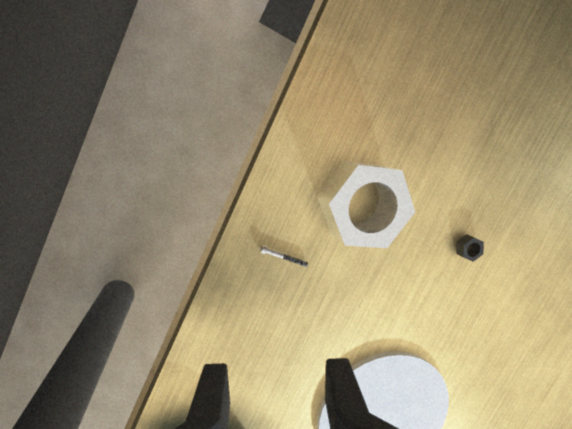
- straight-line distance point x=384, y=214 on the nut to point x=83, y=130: 36.8 inches
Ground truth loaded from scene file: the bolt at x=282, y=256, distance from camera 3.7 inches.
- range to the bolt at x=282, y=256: 3.7 inches
